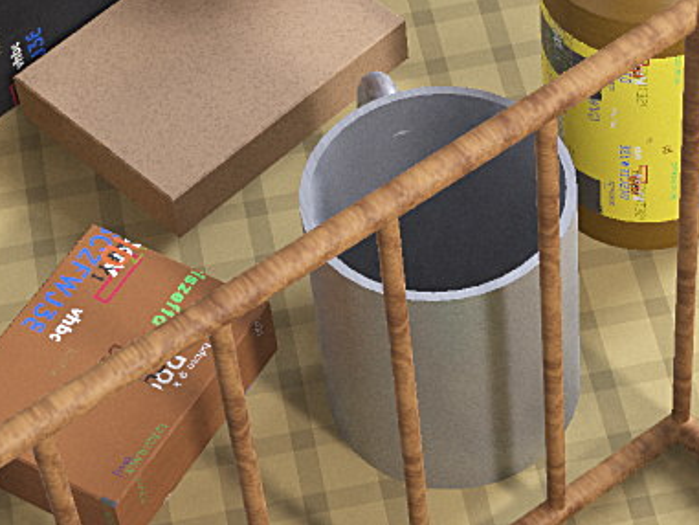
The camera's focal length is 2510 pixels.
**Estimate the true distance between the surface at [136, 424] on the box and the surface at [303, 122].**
14.5 cm.

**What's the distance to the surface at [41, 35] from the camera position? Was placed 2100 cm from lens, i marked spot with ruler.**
Roughly 88.1 cm. The 2100 cm figure must have the wrong number or unit.

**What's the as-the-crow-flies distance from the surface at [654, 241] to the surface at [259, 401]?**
14.1 cm.

